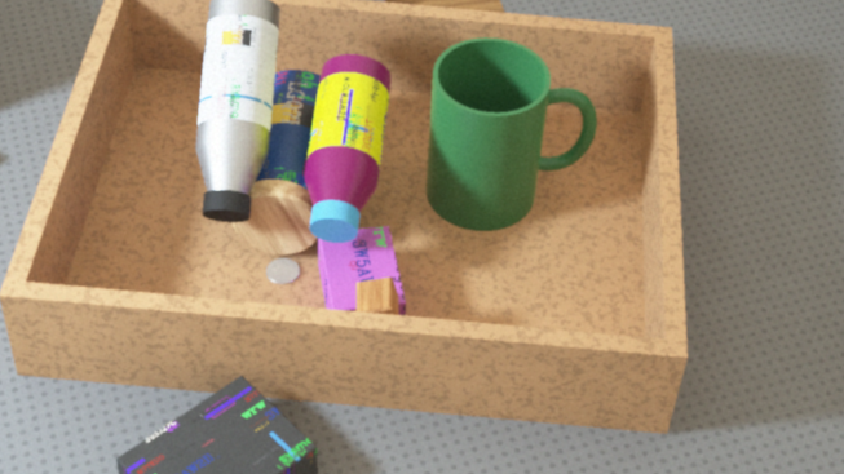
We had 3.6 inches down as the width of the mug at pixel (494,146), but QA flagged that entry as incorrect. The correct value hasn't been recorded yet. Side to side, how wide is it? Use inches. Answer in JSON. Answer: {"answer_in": 4.5}
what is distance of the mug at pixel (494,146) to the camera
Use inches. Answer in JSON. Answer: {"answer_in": 39.2}
